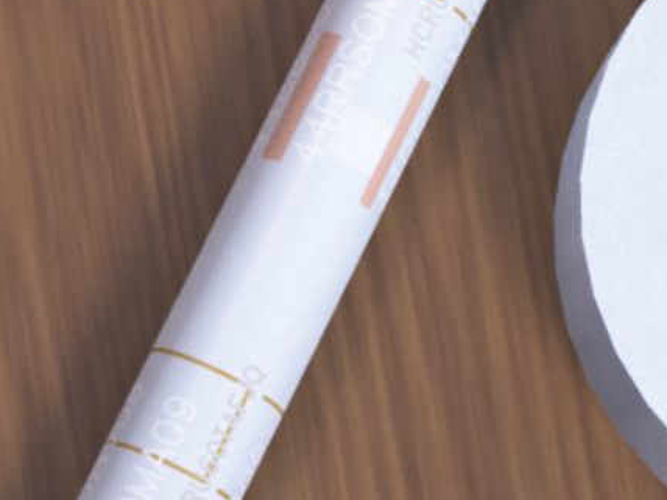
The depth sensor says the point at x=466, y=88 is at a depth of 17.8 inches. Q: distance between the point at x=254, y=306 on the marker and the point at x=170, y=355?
0.3 inches
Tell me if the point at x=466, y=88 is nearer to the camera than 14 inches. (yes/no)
no
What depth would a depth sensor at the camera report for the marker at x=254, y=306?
17.1 inches
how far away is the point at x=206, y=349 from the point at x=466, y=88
1.4 inches
